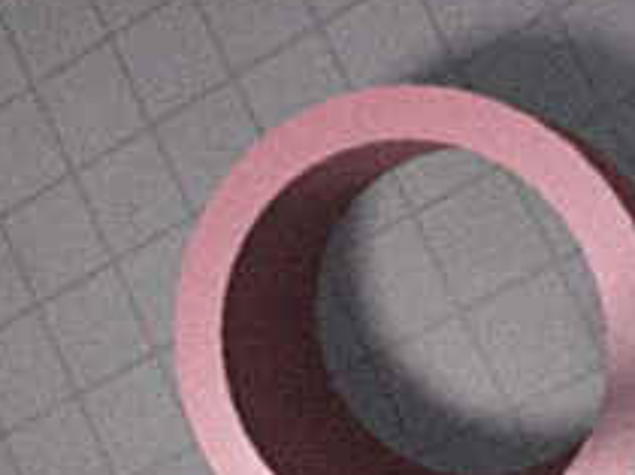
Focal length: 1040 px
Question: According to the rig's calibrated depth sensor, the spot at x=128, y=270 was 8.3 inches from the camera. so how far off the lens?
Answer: 8.3 inches

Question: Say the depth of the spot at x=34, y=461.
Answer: 8.7 inches

